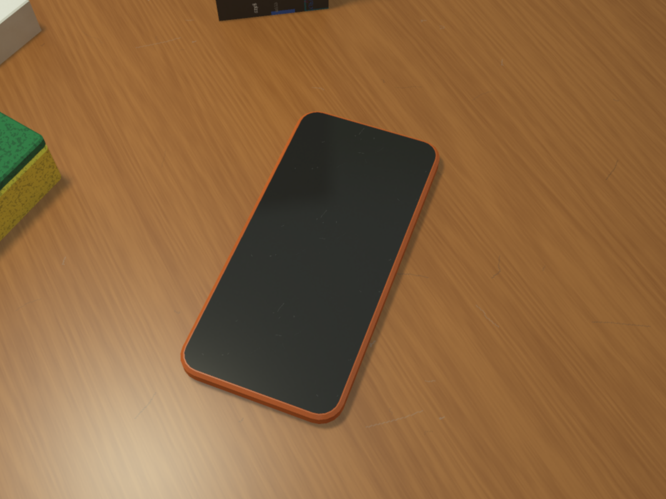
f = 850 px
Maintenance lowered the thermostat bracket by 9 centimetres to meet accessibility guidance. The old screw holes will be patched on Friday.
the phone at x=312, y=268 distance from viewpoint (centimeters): 38
